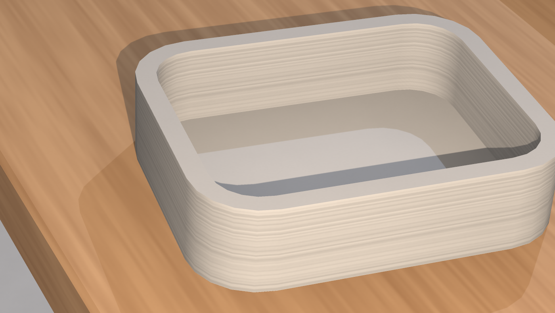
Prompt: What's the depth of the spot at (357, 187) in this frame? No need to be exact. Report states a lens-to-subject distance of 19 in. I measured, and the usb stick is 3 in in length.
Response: 19 in

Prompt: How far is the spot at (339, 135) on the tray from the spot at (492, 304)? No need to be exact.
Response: 4 in

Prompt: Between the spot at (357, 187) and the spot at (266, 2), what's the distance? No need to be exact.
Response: 7 in

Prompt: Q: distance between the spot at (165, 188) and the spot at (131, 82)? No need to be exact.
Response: 3 in

